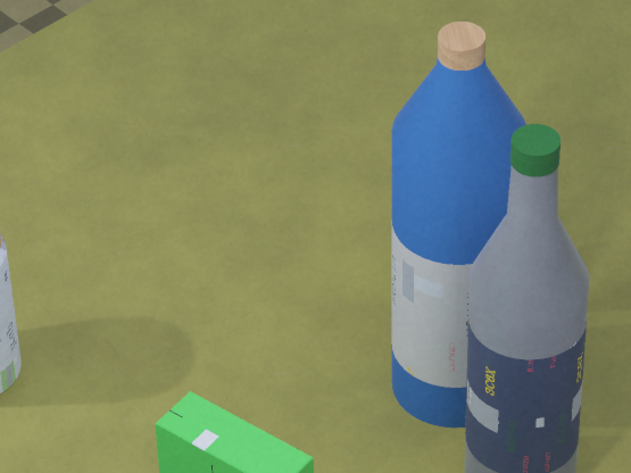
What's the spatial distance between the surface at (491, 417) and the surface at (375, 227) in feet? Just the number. 1
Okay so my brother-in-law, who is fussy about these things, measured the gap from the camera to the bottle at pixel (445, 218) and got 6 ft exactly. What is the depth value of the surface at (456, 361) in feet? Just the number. 6
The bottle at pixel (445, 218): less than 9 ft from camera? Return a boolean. True
